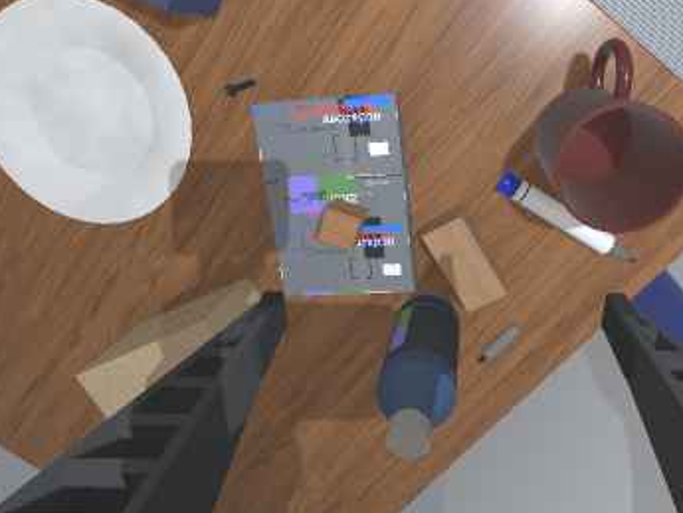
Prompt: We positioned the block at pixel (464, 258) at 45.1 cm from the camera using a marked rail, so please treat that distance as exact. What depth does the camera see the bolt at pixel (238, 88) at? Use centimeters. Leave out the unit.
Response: 47.2

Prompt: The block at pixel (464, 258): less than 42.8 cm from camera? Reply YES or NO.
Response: NO

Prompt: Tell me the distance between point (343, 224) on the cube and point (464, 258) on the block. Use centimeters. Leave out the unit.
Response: 12

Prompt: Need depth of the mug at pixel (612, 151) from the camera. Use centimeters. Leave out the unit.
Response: 40

